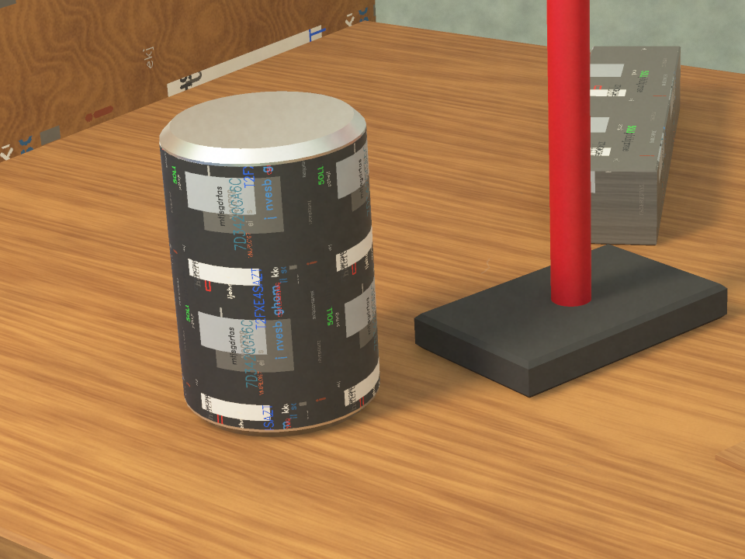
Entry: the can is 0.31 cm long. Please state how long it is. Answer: Roughly 12.6 cm. The 0.31 cm figure must have the wrong number or unit.
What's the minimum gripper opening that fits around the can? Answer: 7.2 cm.
